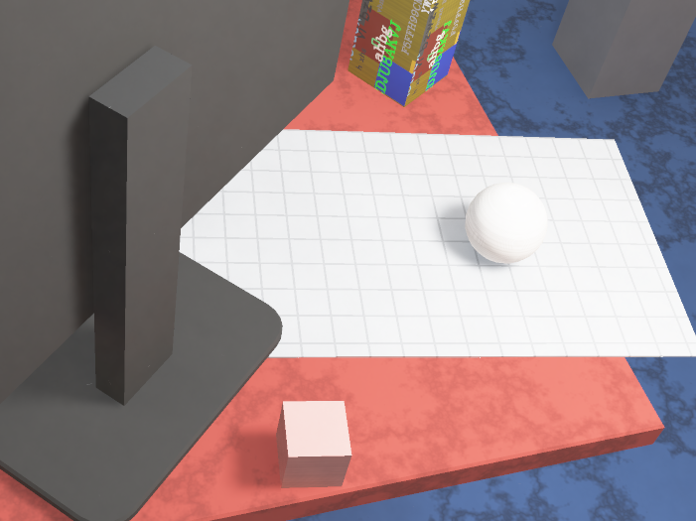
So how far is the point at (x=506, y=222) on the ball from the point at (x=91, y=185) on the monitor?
about 37.2 cm
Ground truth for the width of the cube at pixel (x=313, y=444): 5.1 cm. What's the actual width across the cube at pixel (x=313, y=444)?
5.1 cm
